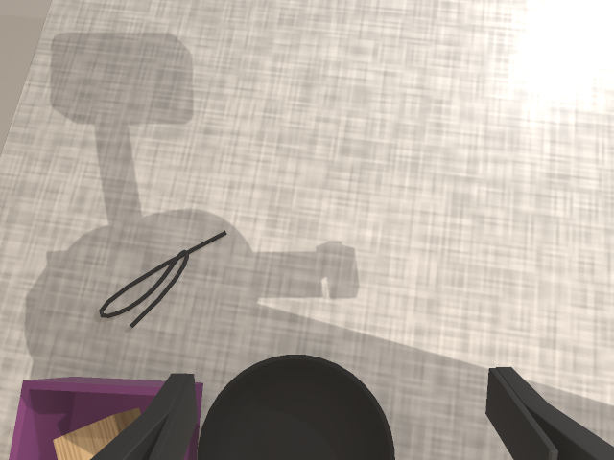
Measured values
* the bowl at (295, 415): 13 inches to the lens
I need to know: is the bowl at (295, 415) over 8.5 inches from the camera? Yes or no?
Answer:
yes
